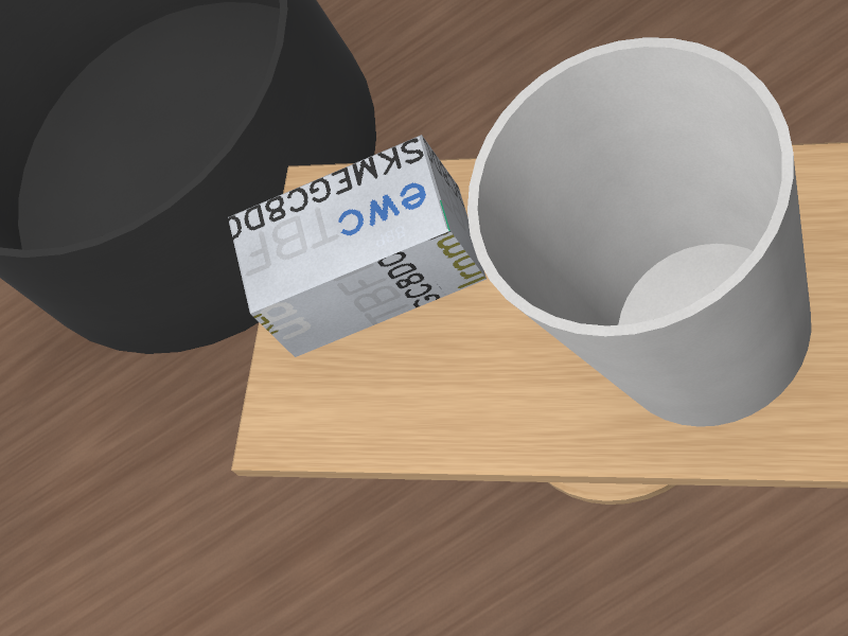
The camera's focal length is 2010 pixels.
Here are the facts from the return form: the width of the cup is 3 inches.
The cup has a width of 3 inches.
